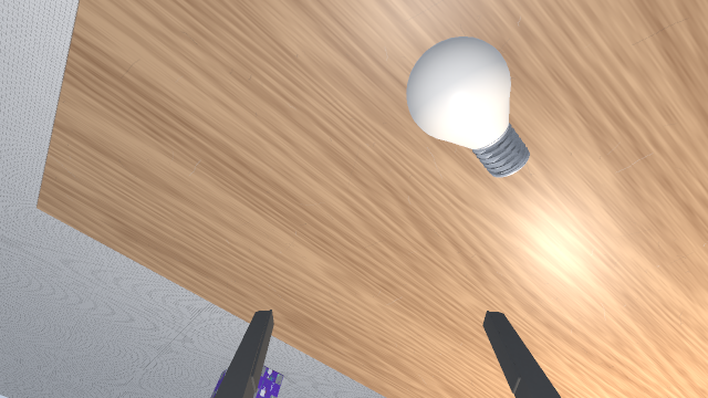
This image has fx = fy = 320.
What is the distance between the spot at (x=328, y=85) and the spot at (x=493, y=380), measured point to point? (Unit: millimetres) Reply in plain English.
I get 405 mm.
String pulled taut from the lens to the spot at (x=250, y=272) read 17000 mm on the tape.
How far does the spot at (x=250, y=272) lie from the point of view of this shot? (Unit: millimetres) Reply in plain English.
I think there's been a mix-up: it looks like 345 mm, not 17000 mm.
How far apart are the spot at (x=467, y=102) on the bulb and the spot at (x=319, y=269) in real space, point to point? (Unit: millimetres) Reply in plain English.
Estimated: 225 mm.
